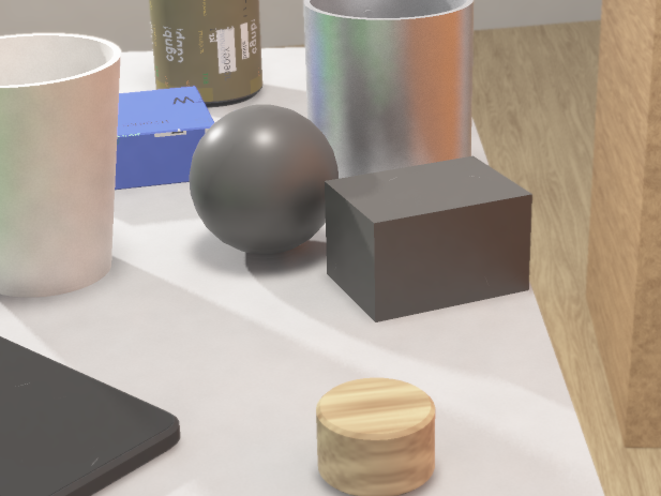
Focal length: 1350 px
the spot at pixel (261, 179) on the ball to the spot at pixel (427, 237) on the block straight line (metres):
0.078
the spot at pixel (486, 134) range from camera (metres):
3.343
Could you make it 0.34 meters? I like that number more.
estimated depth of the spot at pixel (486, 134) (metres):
3.343
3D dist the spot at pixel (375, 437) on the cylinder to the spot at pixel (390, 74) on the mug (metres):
0.247
